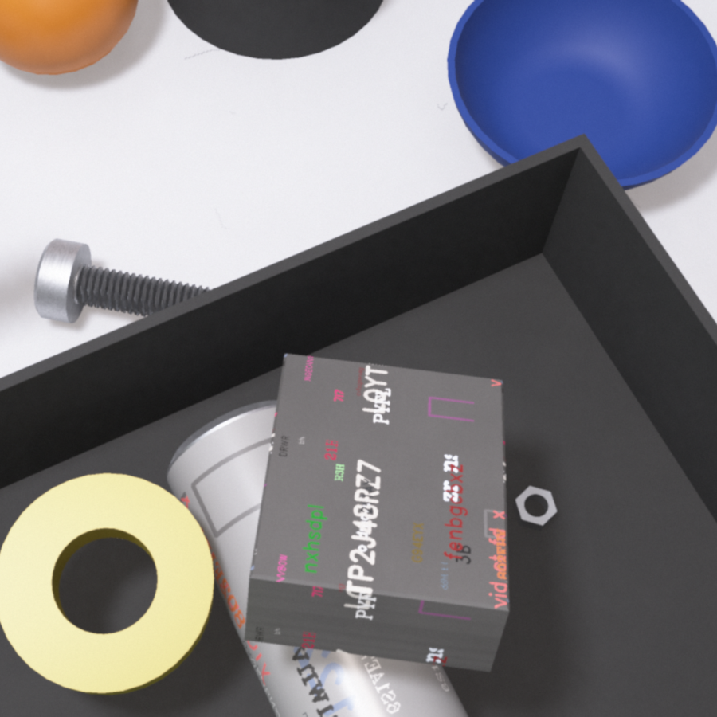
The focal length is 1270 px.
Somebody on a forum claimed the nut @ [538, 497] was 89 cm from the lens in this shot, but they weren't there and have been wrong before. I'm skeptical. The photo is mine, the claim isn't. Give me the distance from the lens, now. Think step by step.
Actual size ≈ 1.6 cm
Edges: (518, 524), (550, 492)
Size in the image = √((550 - 518)² + (524 - 492)²) = 45 px
Depth = focal length · actual size / size in the image = 1270 · 1.6 / 45 = 45.2 cm
